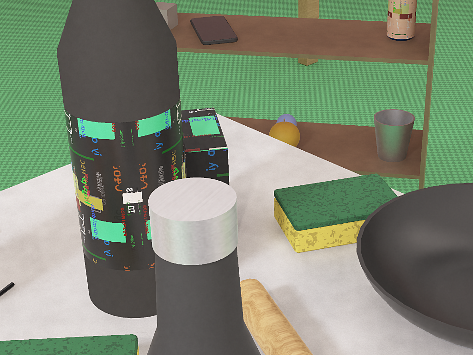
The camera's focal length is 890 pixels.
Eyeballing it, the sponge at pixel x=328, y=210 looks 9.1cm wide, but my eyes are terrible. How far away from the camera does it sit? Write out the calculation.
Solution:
Physical span: about 8.2 cm
Endpoints: (277, 222), (379, 206)
Span in the image = sqrt((379 - 277)^2 + (222 - 206)^2) = 103 px
Depth = focal length * physical span / span in the image = 890 * 8.2 / 103 = 70.9 cm
